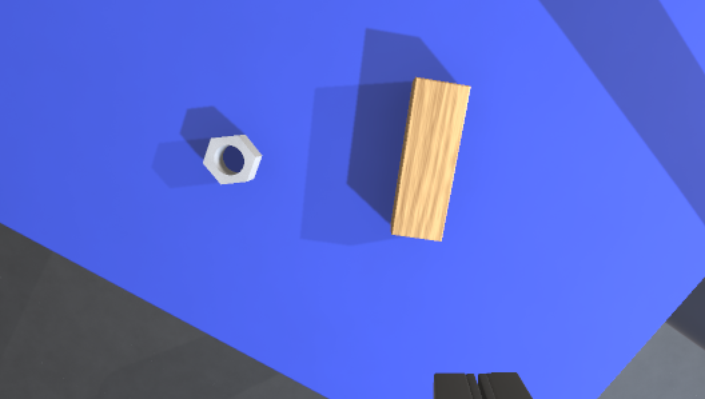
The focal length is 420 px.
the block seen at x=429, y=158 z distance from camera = 11.1 in
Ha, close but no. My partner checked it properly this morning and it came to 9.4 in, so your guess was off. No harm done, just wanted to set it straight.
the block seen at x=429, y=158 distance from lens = 9.4 in
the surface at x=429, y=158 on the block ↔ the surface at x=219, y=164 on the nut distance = 5 in
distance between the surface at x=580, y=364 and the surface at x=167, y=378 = 38 in
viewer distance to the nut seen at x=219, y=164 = 10.5 in
